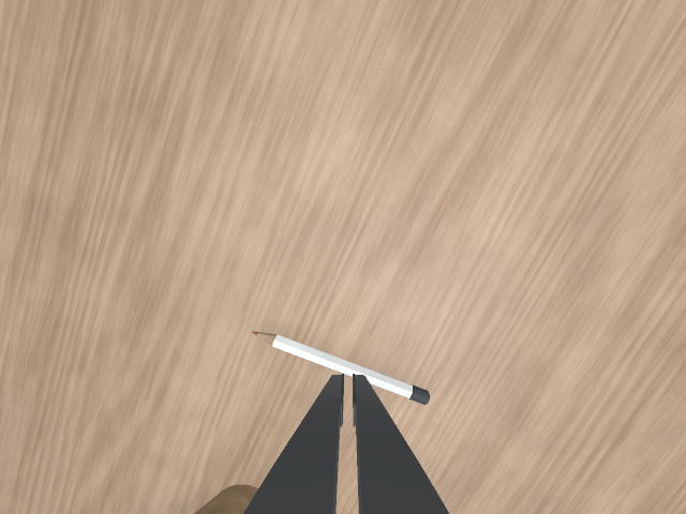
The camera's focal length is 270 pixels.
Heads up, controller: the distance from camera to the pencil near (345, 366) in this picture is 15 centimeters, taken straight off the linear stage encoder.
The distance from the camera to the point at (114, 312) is 16.1 centimeters.
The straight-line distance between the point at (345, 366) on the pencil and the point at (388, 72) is 15.6 centimeters.
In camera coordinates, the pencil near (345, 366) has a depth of 15 centimeters.
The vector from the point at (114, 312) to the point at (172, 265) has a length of 4.9 centimeters.
